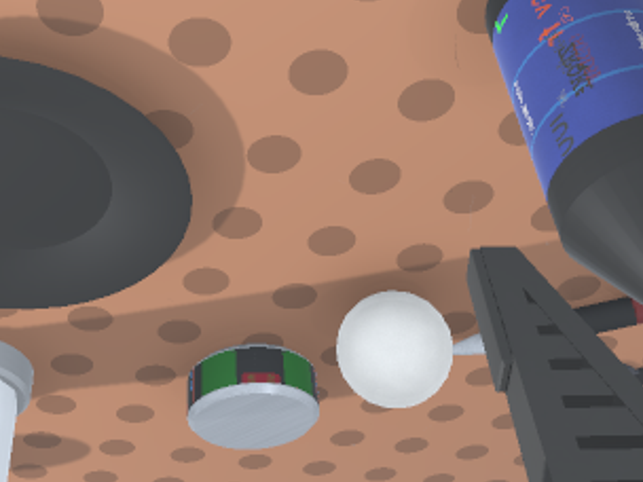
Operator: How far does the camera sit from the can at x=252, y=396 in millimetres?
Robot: The can at x=252, y=396 is at a depth of 541 mm.
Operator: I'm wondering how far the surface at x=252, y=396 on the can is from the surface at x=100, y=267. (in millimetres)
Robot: The direct distance between the surface at x=252, y=396 on the can and the surface at x=100, y=267 works out to 134 mm.
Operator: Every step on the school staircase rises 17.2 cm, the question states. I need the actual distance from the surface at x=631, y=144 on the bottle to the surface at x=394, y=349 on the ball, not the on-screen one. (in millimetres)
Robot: The 3D distance between the surface at x=631, y=144 on the bottle and the surface at x=394, y=349 on the ball comes to 228 mm.
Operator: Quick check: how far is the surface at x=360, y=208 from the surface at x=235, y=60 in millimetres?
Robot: In the real scene, the surface at x=360, y=208 and the surface at x=235, y=60 are separated by 121 mm, point to point.
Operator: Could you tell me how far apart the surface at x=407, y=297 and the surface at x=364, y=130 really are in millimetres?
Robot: A straight line from the surface at x=407, y=297 to the surface at x=364, y=130 would be 123 mm long.
